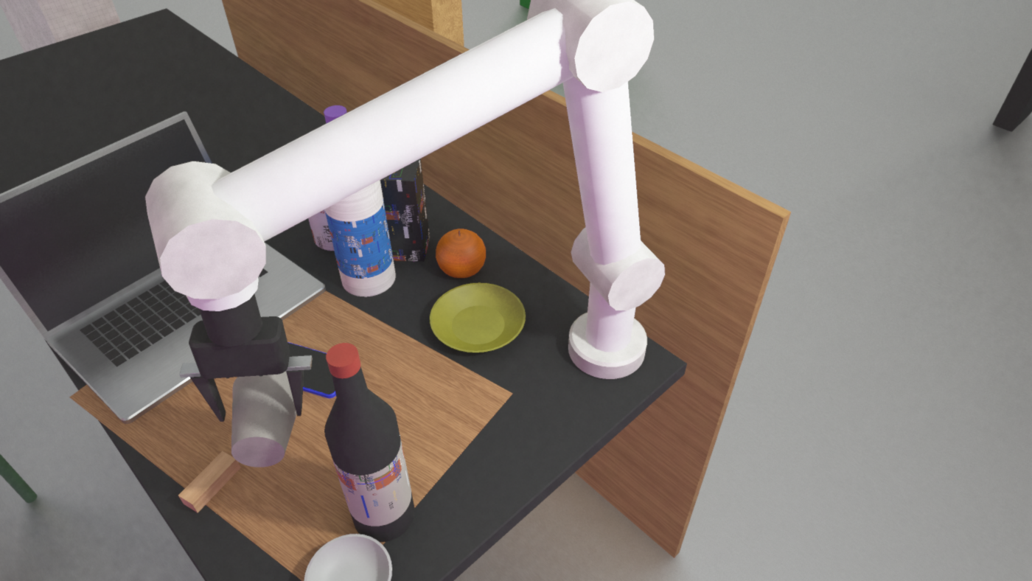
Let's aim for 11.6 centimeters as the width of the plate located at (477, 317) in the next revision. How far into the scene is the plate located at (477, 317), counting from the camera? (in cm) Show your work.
Actual size: about 14.5 cm
Edge pixels: (430, 317), (525, 317)
Size in the image = 525 - 430 = 95 px
Focal length: about 730 px
Depth = focal length * actual size / size in the image = 730 * 14.5 / 95 = 111.4 cm
